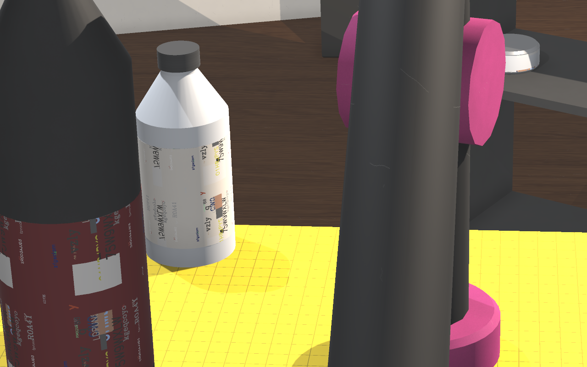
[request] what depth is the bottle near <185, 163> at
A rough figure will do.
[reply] The camera is 122 cm from the bottle near <185, 163>.
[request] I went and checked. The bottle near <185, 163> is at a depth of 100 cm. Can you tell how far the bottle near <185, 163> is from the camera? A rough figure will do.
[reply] That's 100 cm.
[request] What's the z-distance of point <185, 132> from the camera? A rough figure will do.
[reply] 99 cm from the camera.
